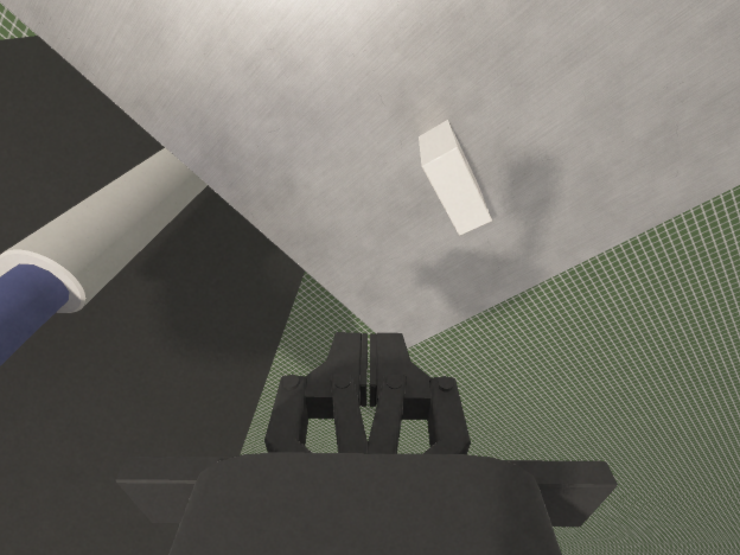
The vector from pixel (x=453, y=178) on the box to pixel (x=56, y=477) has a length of 521 mm.
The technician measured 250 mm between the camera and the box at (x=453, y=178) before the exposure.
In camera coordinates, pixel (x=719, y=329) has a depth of 1250 mm.
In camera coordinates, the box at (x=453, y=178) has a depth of 250 mm.
